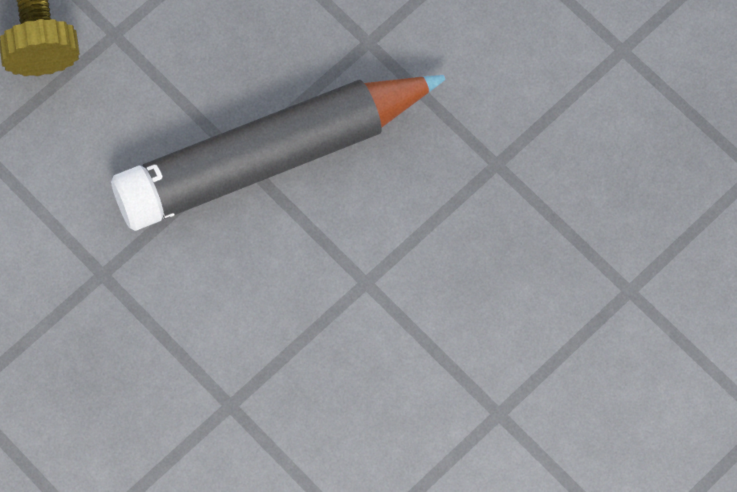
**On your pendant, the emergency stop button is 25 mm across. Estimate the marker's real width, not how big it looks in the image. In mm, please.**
14 mm.

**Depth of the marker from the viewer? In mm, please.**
620 mm.

